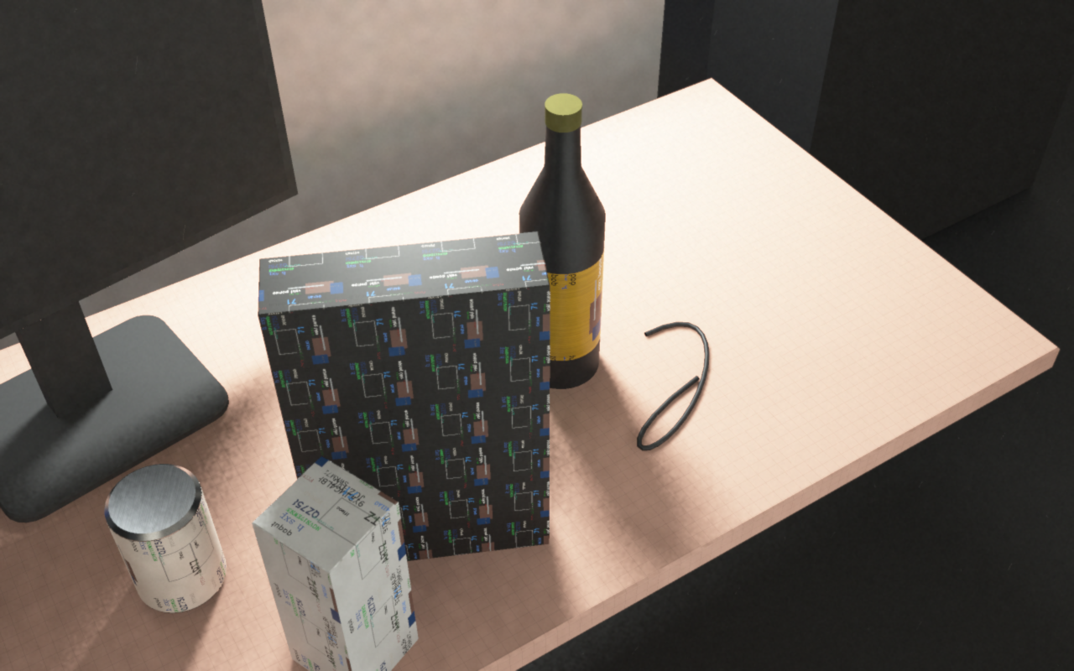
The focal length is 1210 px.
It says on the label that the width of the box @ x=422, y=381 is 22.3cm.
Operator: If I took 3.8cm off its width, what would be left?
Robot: 18.5cm
